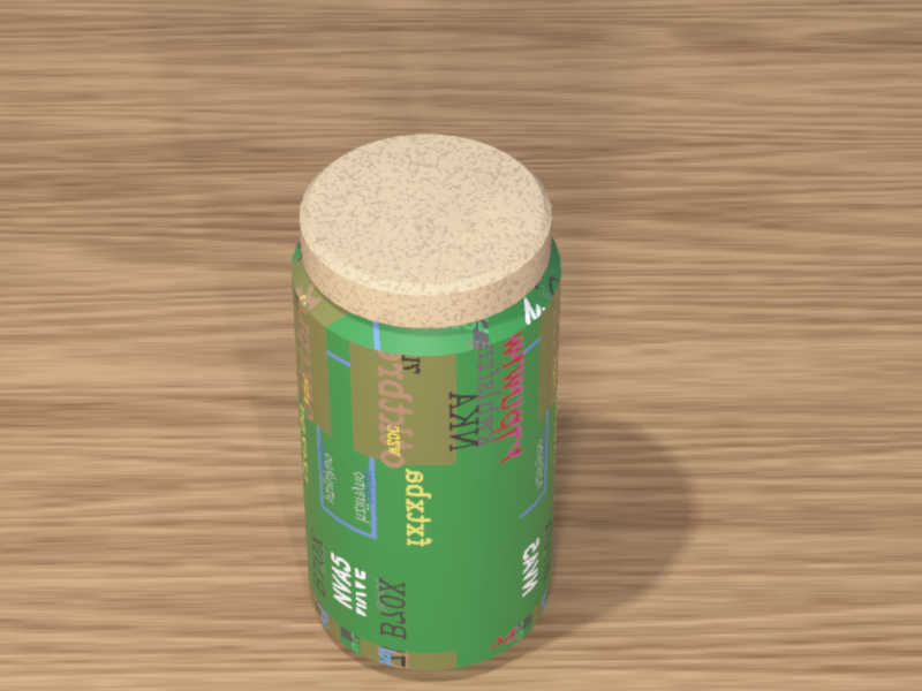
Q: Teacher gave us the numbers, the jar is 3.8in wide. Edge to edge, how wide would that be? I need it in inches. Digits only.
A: 3.8
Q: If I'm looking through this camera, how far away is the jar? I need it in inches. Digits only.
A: 37.8
